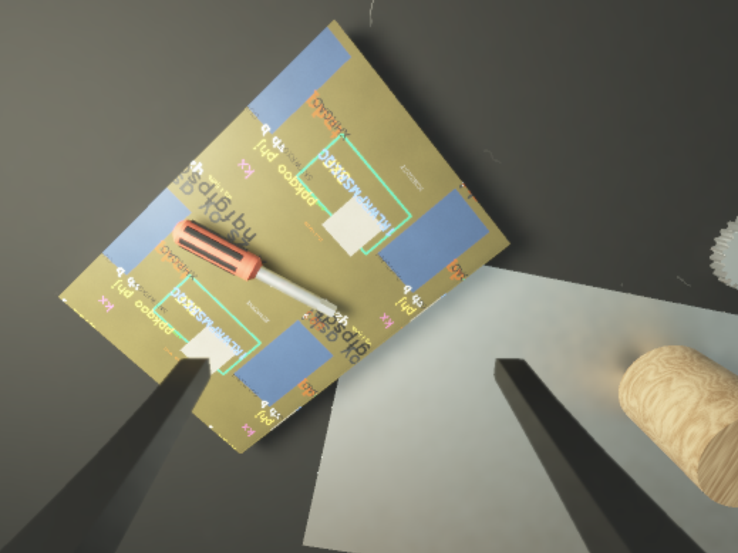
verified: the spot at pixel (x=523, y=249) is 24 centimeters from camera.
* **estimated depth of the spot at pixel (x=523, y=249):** 24 centimeters
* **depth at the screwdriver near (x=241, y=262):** 20.5 centimeters
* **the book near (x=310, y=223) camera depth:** 21.5 centimeters
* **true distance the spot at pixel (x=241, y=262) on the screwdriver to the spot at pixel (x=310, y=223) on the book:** 3.8 centimeters
